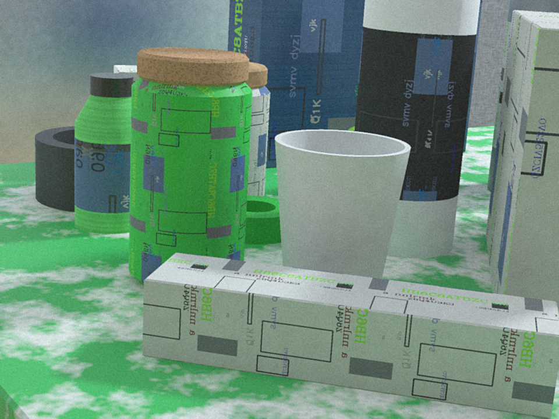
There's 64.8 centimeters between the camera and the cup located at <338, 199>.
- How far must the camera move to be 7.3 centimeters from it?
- 57.5 centimeters.
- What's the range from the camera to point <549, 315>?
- 56.9 centimeters.
